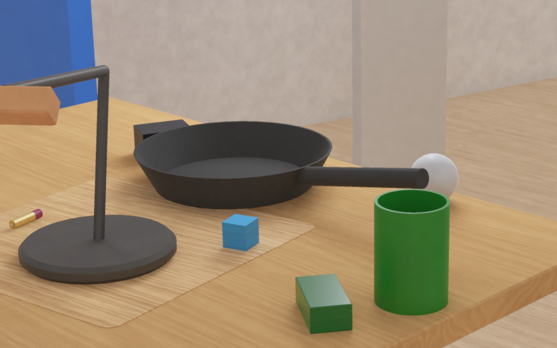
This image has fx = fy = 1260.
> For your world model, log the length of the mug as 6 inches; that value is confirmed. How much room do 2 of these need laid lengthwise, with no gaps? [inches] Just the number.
12
